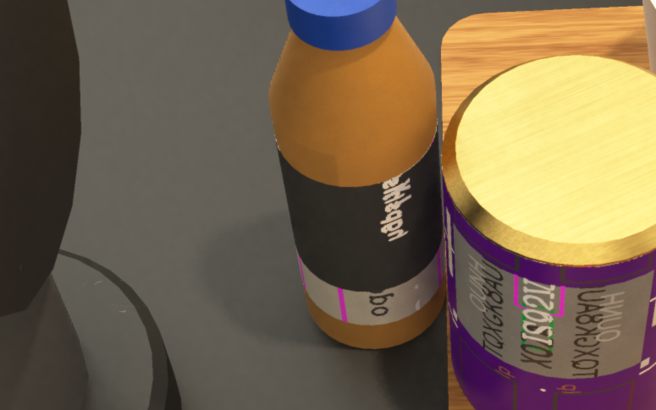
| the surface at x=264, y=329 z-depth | 0.518m |
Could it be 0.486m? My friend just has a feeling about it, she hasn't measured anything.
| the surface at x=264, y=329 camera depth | 0.518m |
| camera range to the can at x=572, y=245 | 0.392m |
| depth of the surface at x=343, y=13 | 0.395m |
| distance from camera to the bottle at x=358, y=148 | 0.424m |
